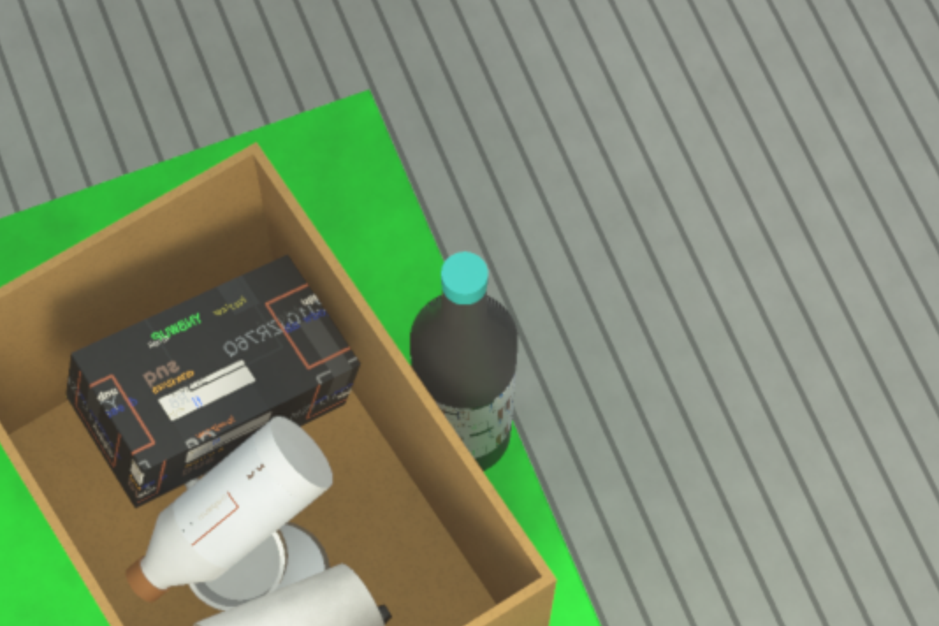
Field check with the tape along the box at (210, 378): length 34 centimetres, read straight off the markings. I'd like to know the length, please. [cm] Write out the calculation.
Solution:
True size ≈ 34.0 cm, as given
No estimate is needed, so the answer is 34.0 cm.
